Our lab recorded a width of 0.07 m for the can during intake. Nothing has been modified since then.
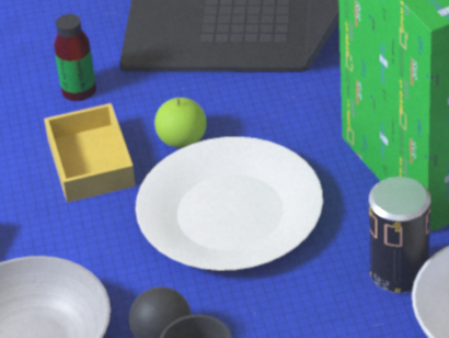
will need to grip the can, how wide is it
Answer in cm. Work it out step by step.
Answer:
Actual size = 7.0 cm (as stated)
So the width is 7.0 cm.
